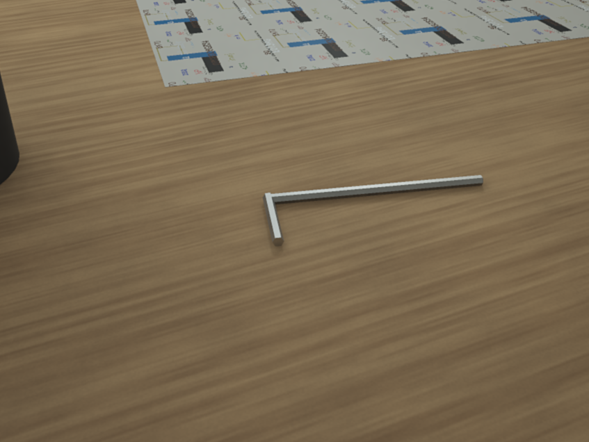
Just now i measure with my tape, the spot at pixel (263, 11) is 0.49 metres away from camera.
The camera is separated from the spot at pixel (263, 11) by 0.49 metres.
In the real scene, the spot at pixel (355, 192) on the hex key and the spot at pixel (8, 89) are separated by 0.207 metres, point to point.
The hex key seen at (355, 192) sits 0.277 metres from the camera.
